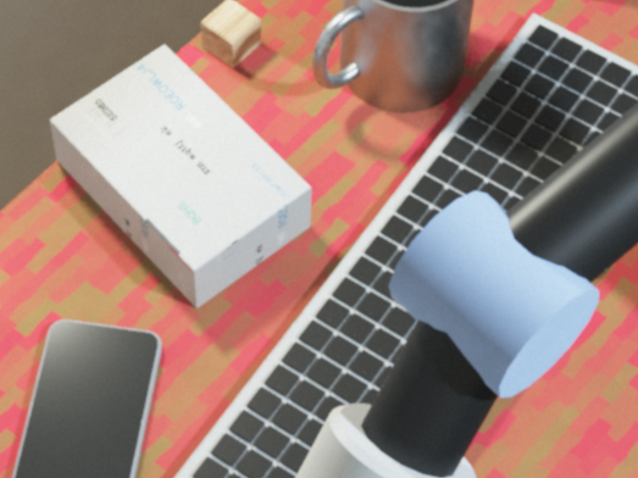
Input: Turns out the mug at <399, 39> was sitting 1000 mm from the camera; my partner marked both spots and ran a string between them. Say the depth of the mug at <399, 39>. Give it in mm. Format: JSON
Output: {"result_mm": 1000}
